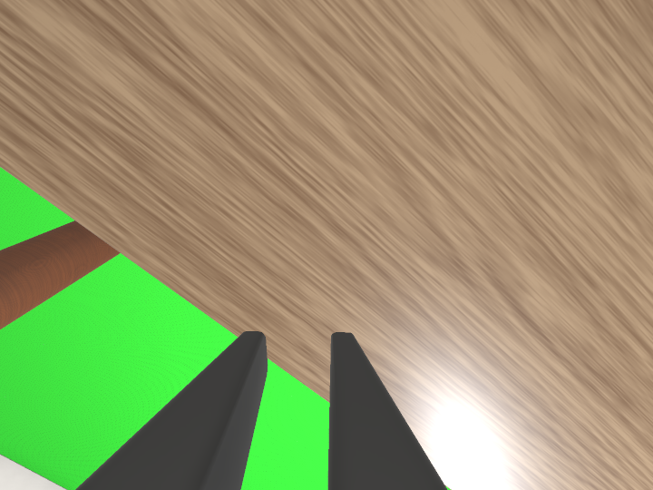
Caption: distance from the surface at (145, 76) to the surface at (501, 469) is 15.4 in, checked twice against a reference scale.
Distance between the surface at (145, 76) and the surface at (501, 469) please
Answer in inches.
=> 15.4 in
